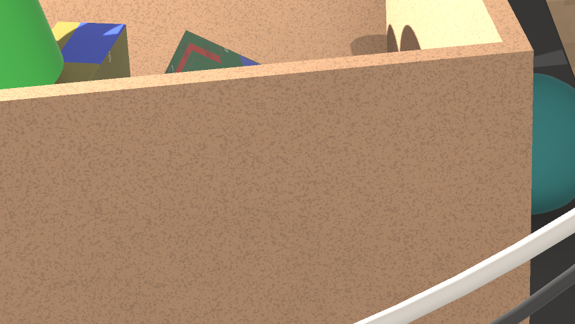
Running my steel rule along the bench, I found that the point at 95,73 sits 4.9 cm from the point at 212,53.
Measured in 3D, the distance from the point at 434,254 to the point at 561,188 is 24.6 cm.
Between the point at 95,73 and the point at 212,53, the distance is 4.9 cm.
